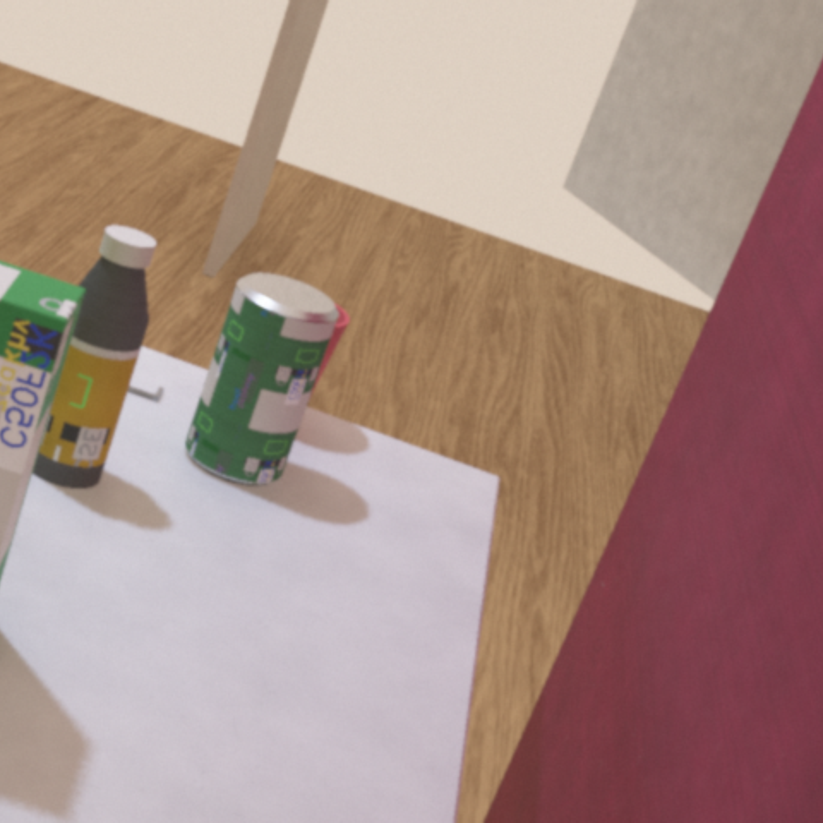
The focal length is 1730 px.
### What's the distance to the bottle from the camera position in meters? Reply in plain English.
Close to 0.986 m.

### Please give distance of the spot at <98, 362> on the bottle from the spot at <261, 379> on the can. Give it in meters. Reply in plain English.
Around 0.122 m.

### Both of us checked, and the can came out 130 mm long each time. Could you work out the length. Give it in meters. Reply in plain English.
0.13 m.

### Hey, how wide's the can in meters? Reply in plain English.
0.063 m

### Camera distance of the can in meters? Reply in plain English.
It's 1.045 m away.

